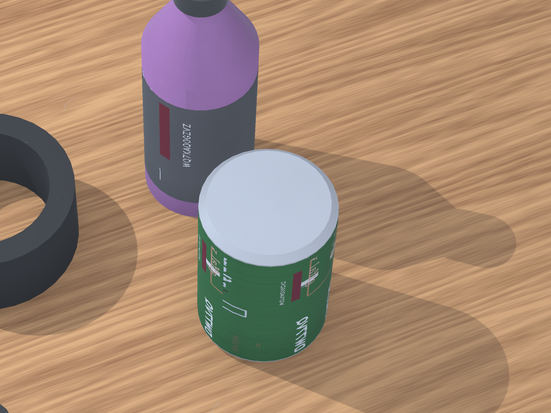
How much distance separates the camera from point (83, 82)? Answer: Looks like 117 centimeters.
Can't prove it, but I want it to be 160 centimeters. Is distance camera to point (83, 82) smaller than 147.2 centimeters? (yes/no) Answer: Yes
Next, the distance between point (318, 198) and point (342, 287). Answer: About 11.3 centimeters apart.
